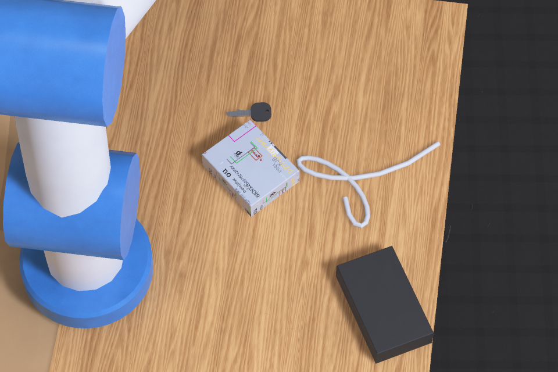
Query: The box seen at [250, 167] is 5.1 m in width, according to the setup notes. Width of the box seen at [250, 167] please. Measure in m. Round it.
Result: 5.1 m can't be right. It looks like about 0.1 m.
